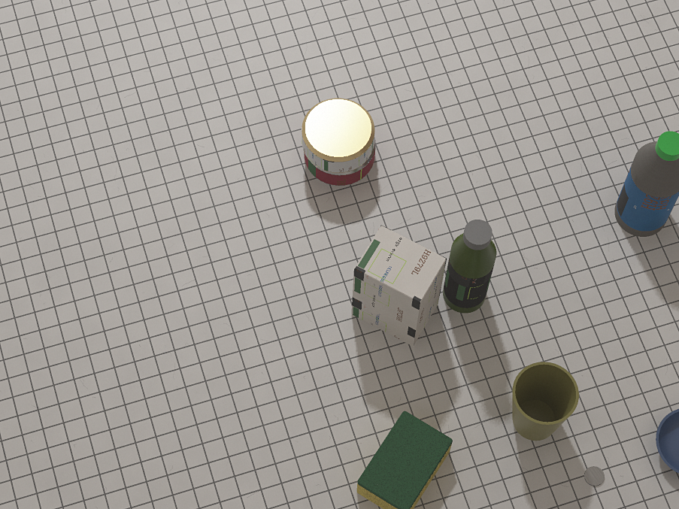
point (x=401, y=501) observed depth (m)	1.58
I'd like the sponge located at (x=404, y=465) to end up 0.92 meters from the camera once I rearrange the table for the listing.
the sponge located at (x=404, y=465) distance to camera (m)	1.6
